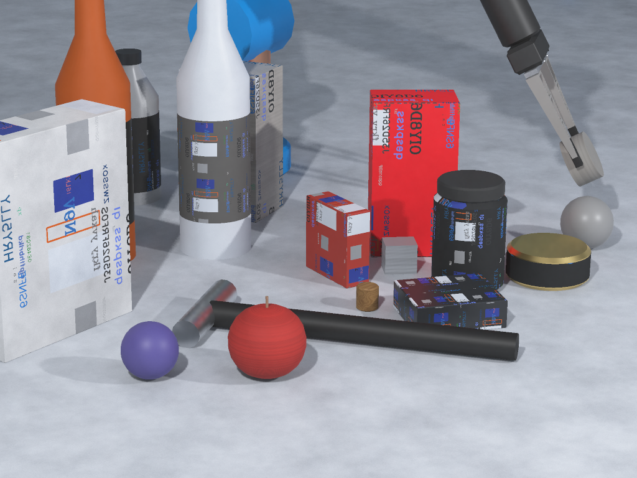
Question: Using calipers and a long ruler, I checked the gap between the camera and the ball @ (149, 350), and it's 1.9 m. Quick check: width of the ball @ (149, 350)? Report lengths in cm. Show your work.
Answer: Depth ≈ 190.0 cm, as given
Opposite edges: (129, 370), (170, 329)
Apparent size = √((170 - 129)² + (370 - 329)²) = 58 px
Focal length ≈ 1610 px
Real size = depth · apparent size / focal length = 190.0 · 58 / 1610 = 6.8 cm
